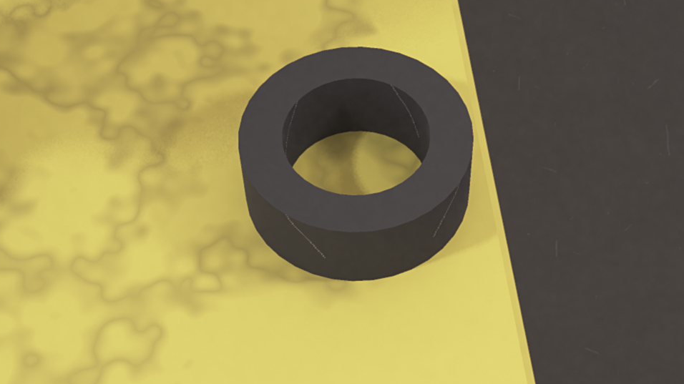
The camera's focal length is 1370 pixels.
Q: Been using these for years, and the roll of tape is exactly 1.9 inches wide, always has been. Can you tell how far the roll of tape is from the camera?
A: 12.1 inches
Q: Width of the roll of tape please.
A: 1.9 inches
